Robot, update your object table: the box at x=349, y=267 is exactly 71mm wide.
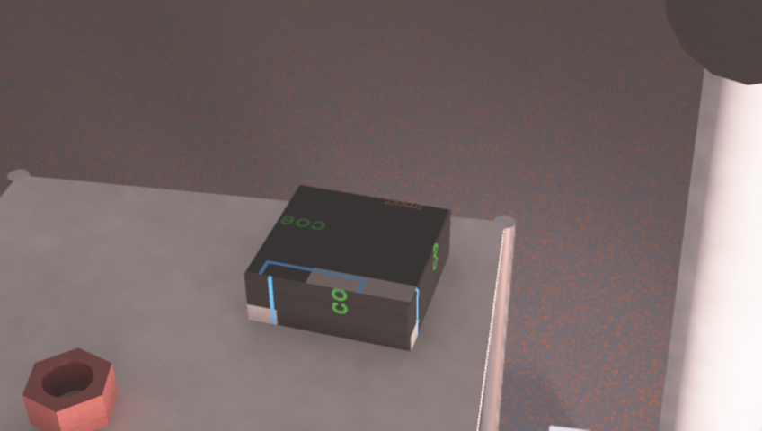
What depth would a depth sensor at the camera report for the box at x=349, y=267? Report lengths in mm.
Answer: 408mm.
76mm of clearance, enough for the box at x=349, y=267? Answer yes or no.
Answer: Yes.
